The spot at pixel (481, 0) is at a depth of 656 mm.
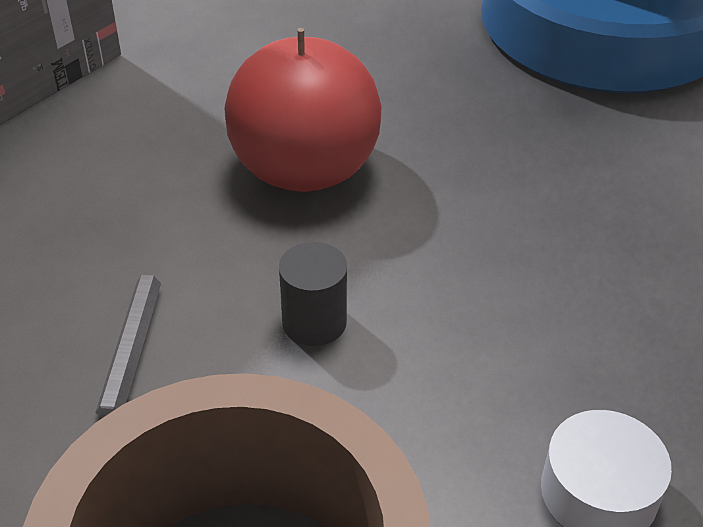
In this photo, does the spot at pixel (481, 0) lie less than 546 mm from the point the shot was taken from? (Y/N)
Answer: N
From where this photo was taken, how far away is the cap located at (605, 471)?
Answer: 384 mm
